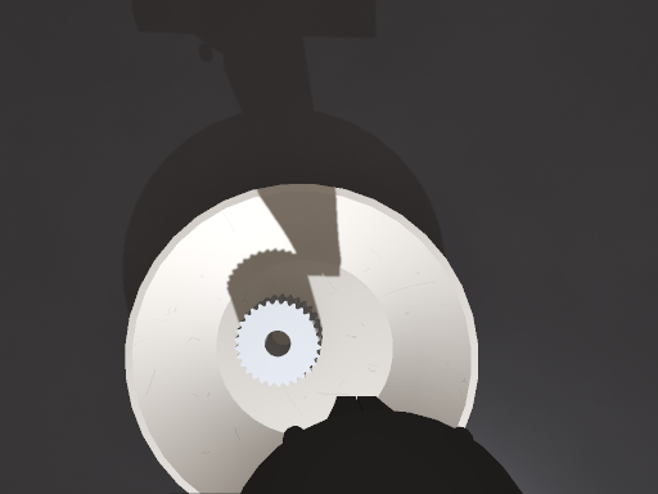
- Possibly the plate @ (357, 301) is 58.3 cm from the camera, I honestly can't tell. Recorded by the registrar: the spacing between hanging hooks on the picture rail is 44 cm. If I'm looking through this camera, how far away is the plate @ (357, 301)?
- 19 cm
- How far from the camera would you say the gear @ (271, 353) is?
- 17.5 cm
